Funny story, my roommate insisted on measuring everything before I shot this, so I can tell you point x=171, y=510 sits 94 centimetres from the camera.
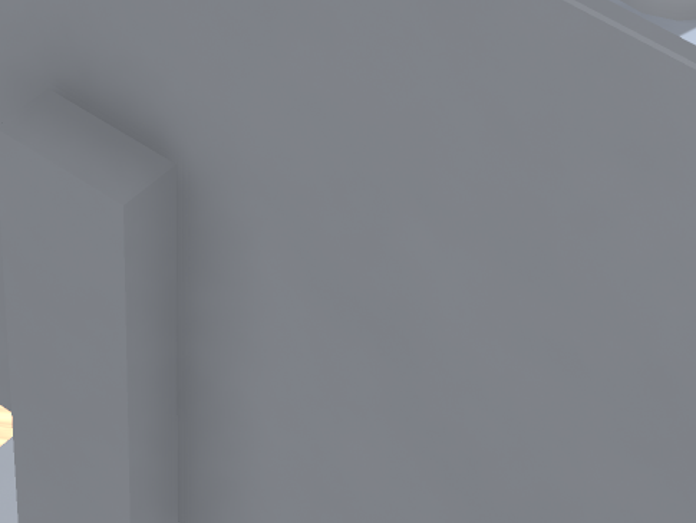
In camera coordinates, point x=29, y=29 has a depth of 86 centimetres.
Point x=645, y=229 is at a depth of 74 centimetres.
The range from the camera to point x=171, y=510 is 94 centimetres.
